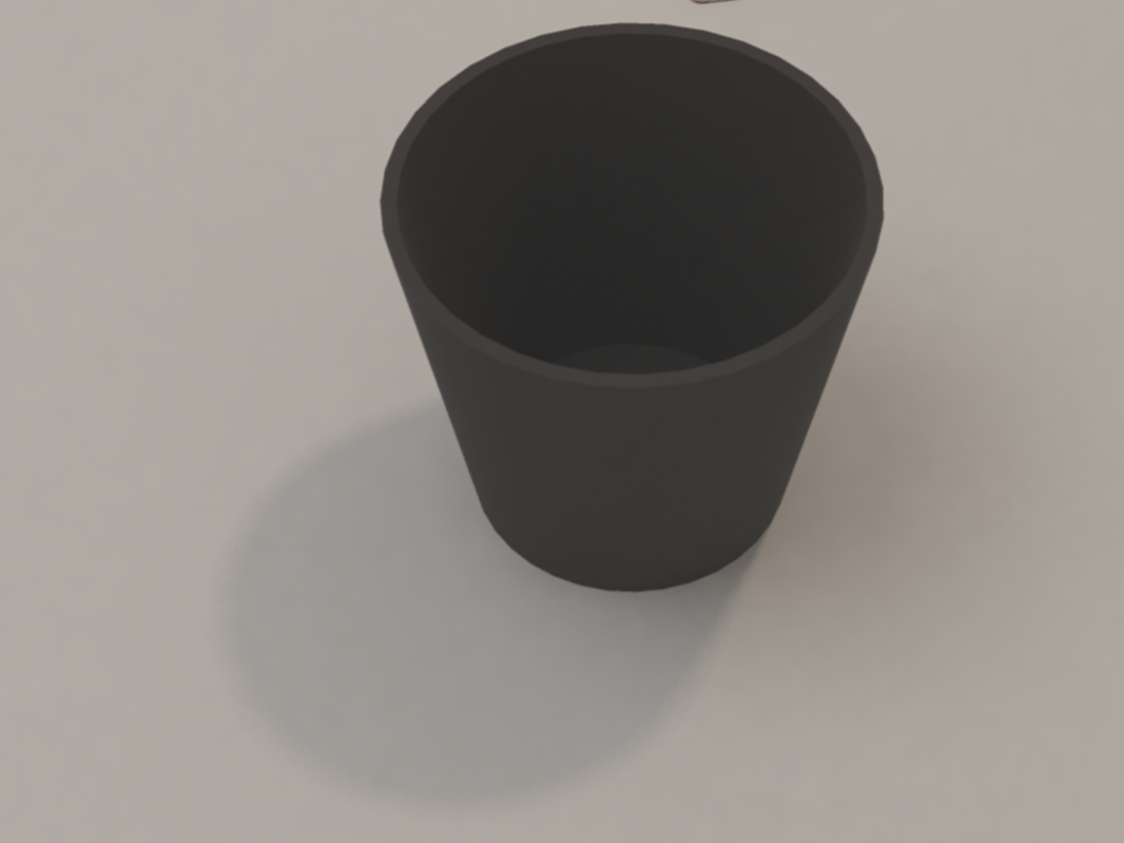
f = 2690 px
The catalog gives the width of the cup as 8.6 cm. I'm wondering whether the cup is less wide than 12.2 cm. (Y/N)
Y
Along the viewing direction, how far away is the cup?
Around 54.6 cm
